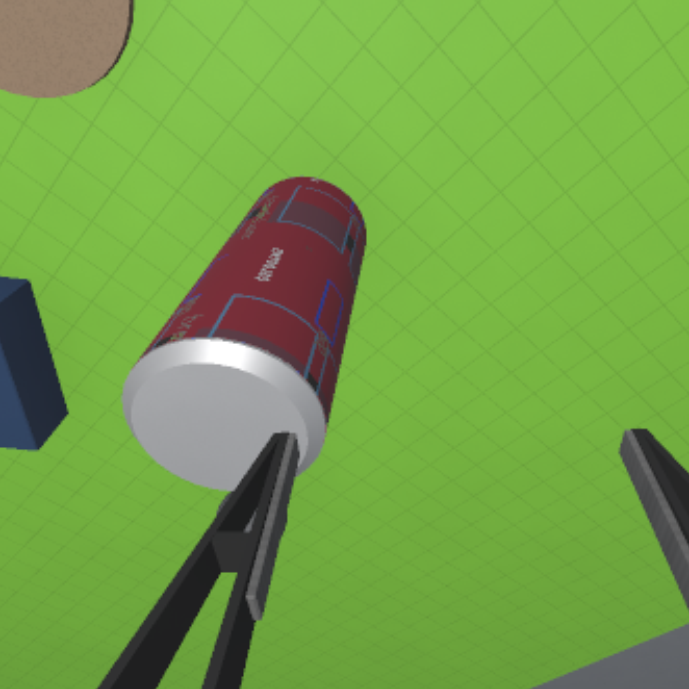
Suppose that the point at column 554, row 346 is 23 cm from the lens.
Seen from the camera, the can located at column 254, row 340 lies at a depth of 11.5 cm.
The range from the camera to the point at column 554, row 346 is 23 cm.
